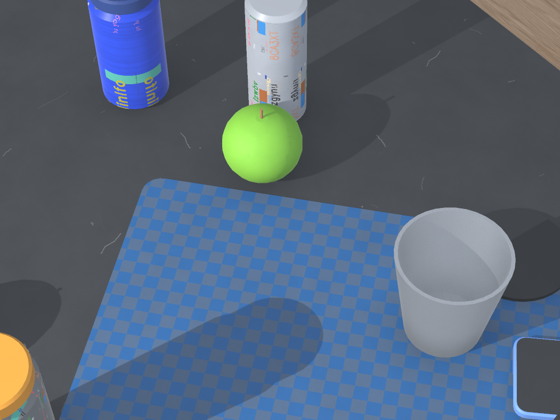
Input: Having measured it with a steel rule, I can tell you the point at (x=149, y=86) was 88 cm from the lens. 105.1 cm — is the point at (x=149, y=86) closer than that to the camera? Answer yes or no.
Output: Yes
